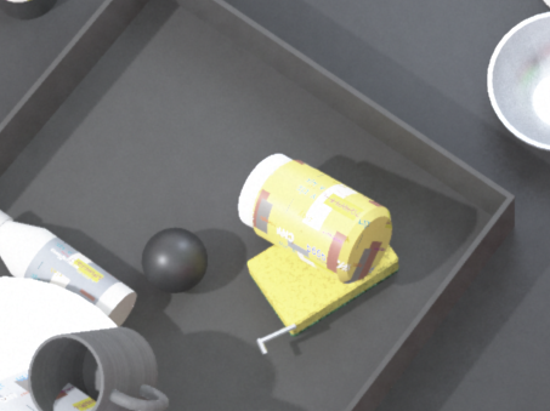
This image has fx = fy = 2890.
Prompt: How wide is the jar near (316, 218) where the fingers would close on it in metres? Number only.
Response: 0.07

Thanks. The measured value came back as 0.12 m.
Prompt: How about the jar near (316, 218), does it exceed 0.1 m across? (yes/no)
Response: Yes

